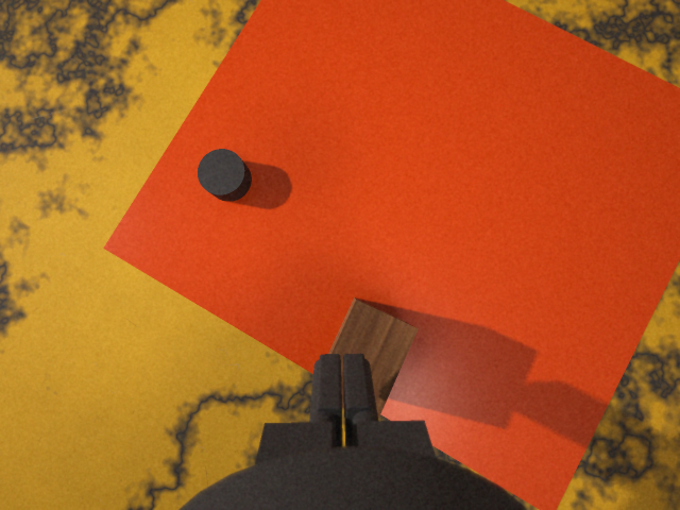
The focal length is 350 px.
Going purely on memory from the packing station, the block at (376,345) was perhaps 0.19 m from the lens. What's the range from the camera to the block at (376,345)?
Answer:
0.145 m
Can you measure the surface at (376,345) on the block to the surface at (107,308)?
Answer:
0.147 m
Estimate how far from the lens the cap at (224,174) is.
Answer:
0.181 m
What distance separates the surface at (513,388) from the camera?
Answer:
0.181 m
